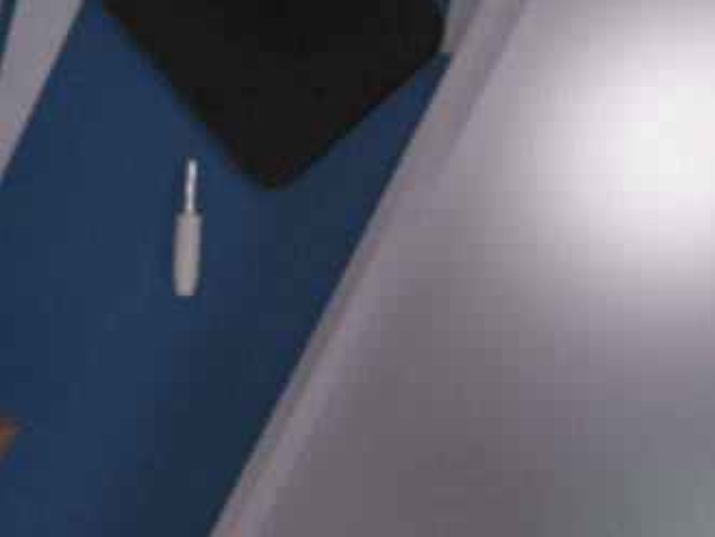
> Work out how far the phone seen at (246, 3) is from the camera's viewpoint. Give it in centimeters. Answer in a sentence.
The z-distance from the camera to the phone seen at (246, 3) is 26.7 cm.
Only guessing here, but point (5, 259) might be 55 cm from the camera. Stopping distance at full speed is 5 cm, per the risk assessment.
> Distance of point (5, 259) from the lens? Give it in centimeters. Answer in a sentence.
The camera sees point (5, 259) at a depth of 28.1 cm.
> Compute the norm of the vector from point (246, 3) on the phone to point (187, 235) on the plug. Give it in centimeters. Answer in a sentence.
Point (246, 3) on the phone and point (187, 235) on the plug are 7.7 cm apart.
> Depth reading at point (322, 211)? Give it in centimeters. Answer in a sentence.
Point (322, 211) is at a depth of 26.4 cm.
